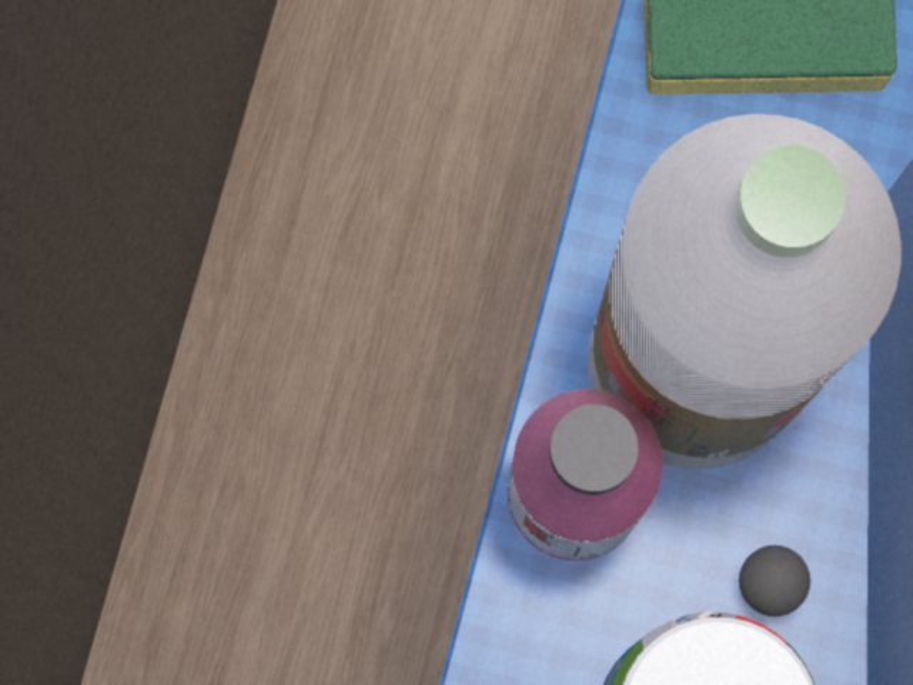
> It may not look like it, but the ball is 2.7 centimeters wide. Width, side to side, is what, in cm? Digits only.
2.7
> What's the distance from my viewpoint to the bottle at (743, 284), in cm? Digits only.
77.4
